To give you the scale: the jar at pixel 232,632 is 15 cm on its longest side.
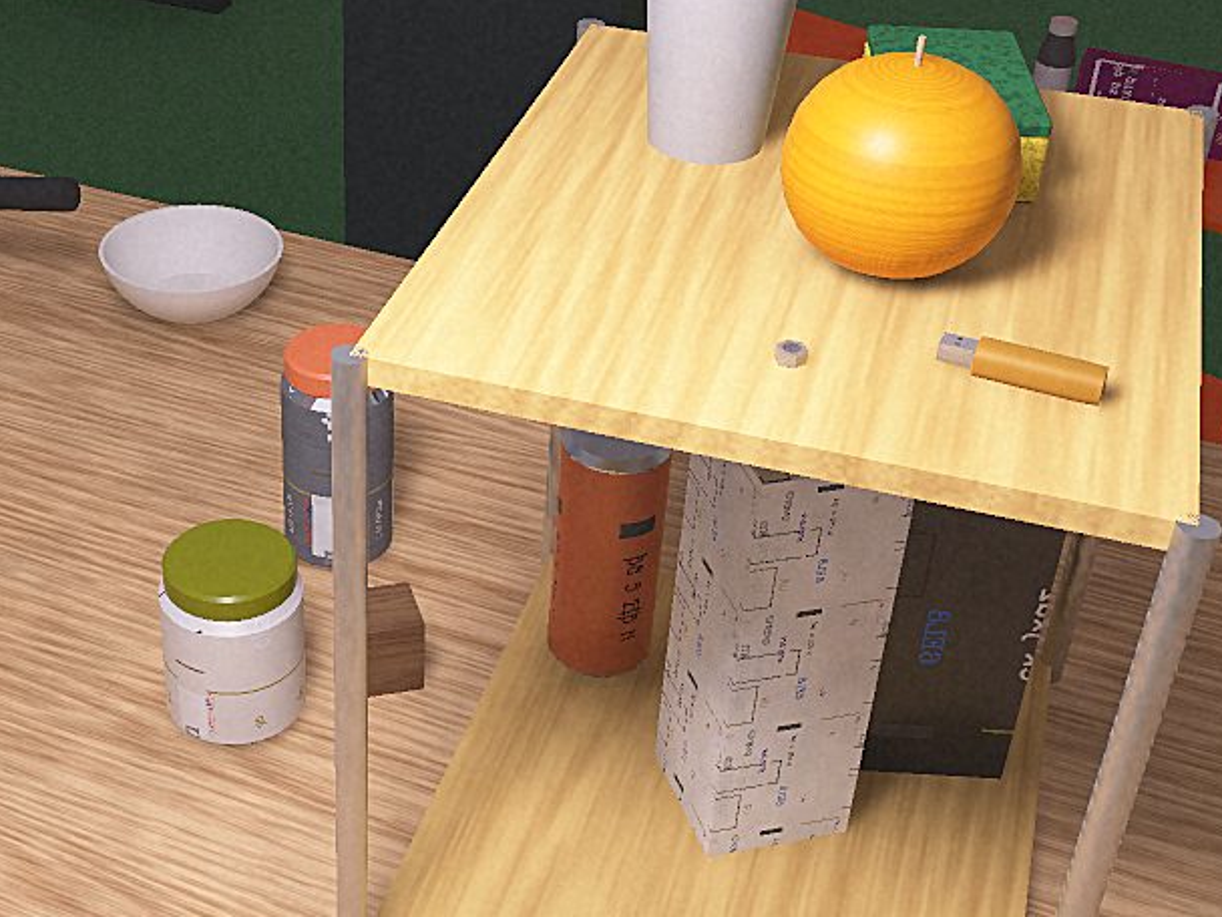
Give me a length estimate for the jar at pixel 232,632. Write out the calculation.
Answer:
True size = 15.0 cm (from the question)
Answer: 15.0 cm
